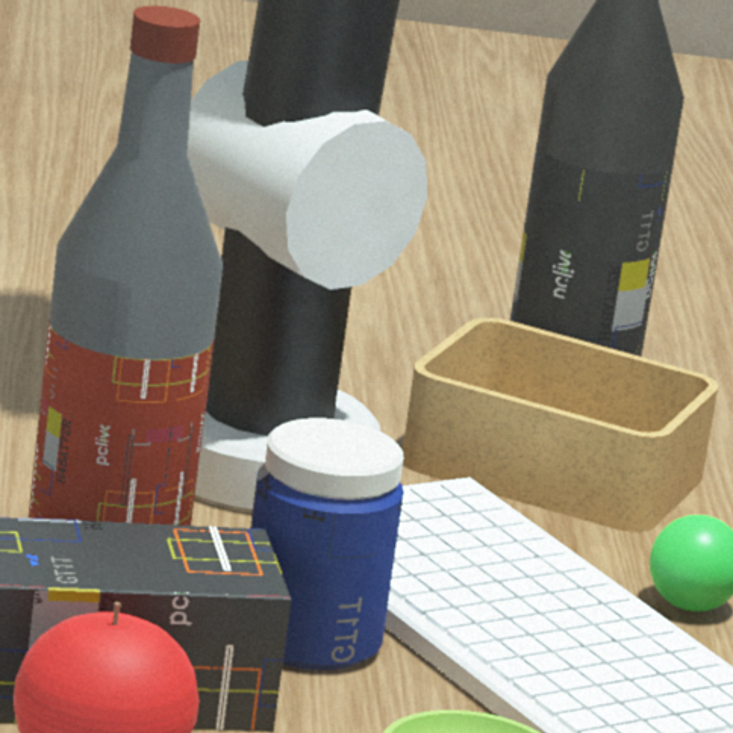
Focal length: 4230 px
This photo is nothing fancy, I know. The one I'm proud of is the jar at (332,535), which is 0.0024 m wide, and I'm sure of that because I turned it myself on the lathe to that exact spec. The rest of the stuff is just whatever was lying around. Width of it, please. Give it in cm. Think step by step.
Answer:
0.0024 m can't be right, so I'll go by the picture.
Depth ≈ 198.6 cm
Edges: (268, 537), (394, 555)
Apparent size = √((394 − 268)² + (555 − 537)²) = 127 px
Real size = depth × apparent size / focal length = 198.6 × 127 / 4230 = 6.0 cm
